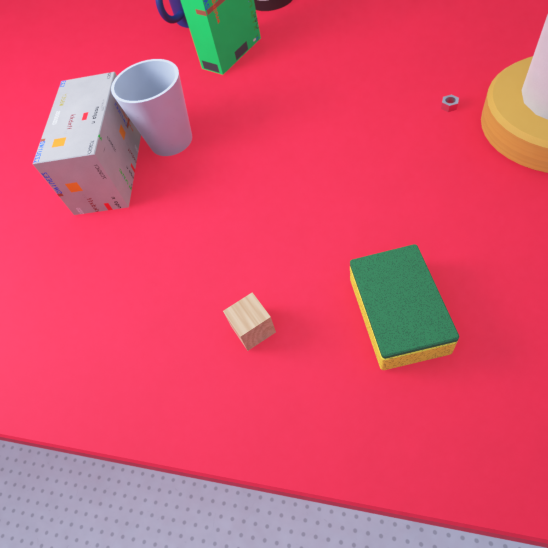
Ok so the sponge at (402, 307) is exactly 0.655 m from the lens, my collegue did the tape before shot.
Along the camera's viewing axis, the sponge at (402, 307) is 0.655 m out.
